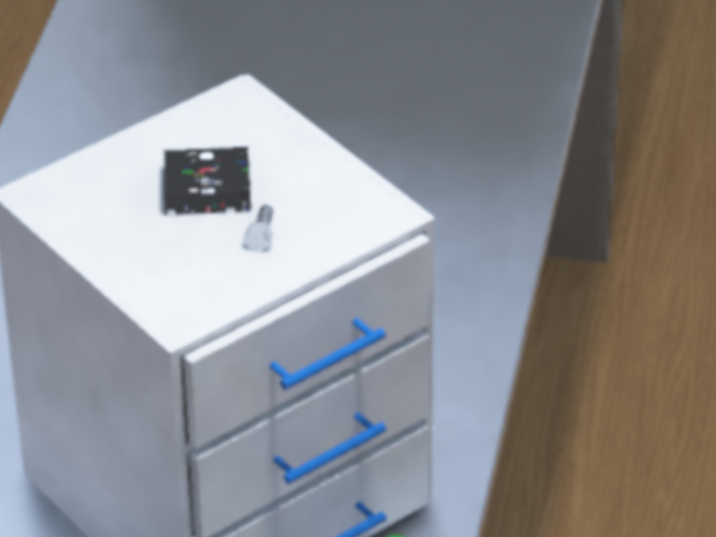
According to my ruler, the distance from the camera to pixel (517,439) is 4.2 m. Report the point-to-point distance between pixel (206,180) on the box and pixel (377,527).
About 0.44 m
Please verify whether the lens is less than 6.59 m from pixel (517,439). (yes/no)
Yes
